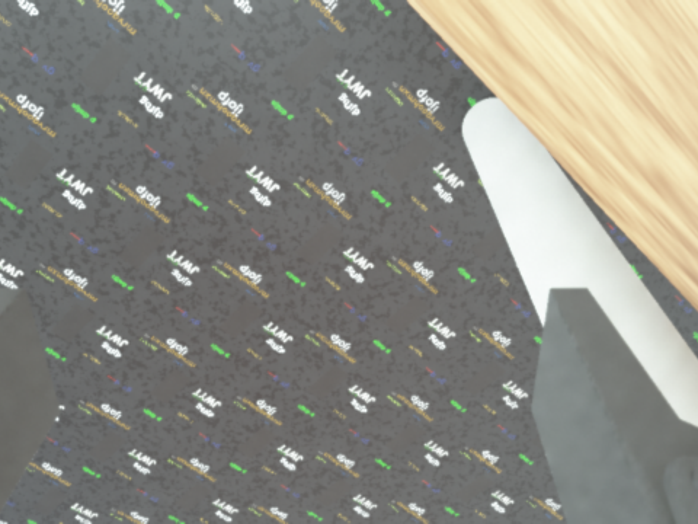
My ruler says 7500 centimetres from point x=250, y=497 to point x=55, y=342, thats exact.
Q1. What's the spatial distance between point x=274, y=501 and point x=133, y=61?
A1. 89.8 centimetres

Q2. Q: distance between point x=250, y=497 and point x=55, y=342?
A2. Roughly 49.6 centimetres. The 7500 centimetres figure must have the wrong number or unit.

